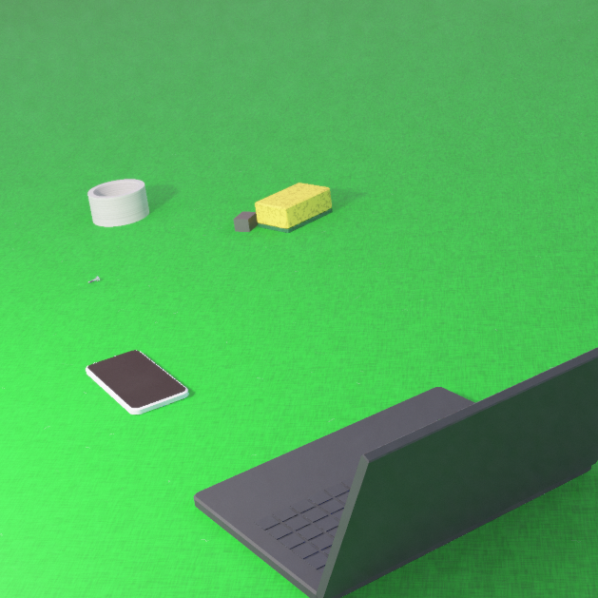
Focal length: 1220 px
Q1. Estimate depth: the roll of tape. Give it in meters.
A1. 1.93 m

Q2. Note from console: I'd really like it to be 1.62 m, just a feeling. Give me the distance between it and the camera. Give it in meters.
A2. 1.93 m

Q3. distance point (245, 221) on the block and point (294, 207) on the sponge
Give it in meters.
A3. 0.08 m

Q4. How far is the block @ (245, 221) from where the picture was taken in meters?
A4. 1.81 m

